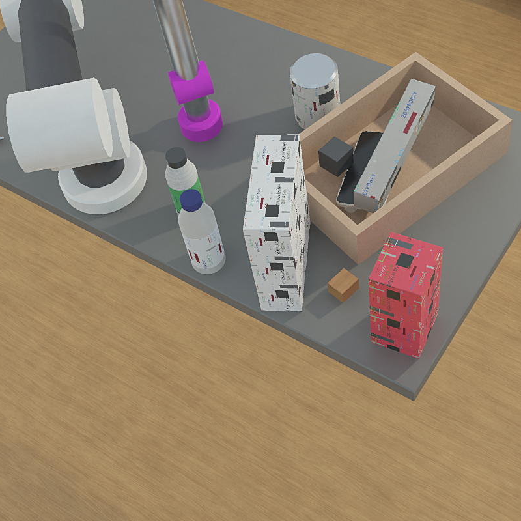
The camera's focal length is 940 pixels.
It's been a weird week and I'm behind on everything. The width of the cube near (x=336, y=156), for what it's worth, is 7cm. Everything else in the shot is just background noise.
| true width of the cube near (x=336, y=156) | 7cm |
